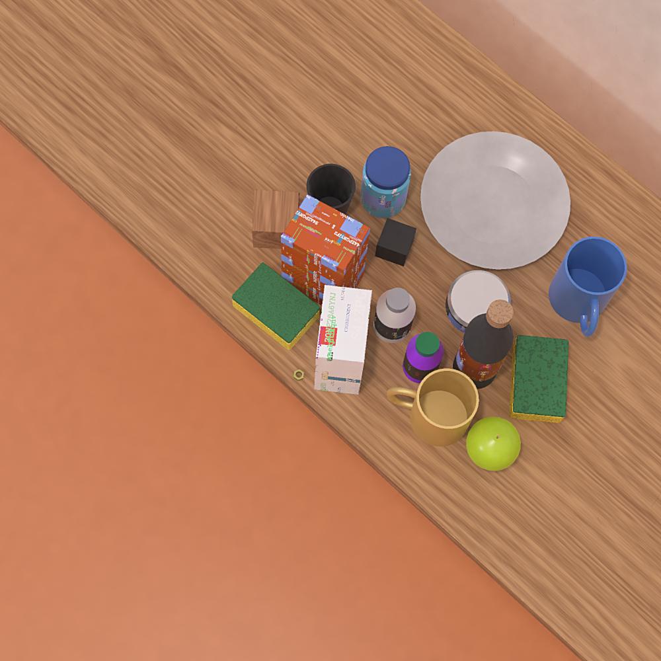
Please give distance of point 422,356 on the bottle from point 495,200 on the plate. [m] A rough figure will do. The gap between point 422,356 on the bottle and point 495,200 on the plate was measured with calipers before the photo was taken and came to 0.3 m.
The answer is 0.3 m.
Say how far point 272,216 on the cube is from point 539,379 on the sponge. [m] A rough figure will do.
Straight line: 0.4 m.
